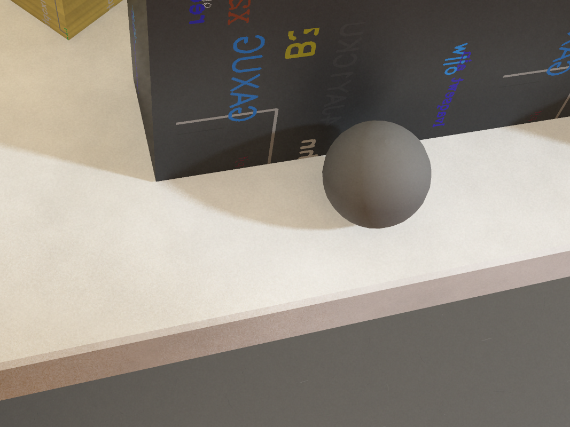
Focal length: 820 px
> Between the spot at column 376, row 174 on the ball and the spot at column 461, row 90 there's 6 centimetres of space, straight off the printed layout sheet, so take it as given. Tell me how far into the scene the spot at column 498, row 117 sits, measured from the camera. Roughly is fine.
About 34 centimetres
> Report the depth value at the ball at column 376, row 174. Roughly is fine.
About 29 centimetres
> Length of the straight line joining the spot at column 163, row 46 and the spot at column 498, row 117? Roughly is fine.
About 15 centimetres
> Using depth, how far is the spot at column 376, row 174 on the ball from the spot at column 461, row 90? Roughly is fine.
6 centimetres
